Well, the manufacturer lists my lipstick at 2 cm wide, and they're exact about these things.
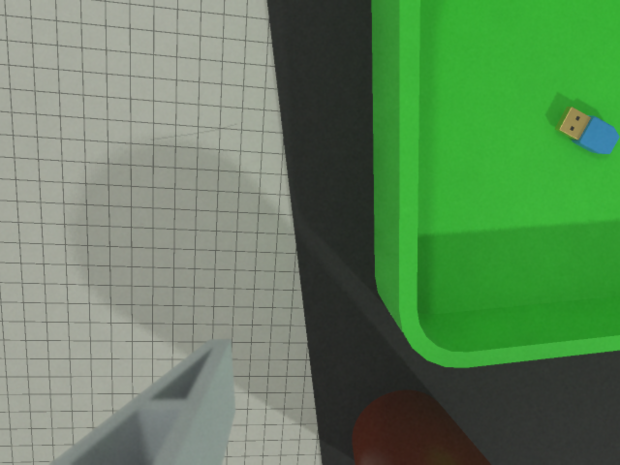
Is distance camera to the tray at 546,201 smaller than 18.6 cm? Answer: No
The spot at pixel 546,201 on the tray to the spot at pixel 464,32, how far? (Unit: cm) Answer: Approximately 9.4 cm
